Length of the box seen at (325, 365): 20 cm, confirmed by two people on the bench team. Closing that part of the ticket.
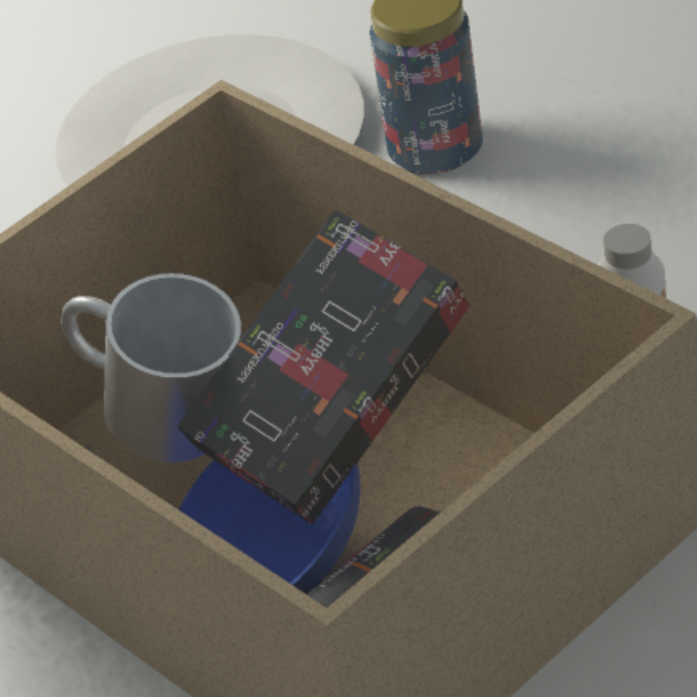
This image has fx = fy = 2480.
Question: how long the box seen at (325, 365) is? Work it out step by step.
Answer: Physical size = 20.0 cm (your figure)
So the length is 20.0 cm.
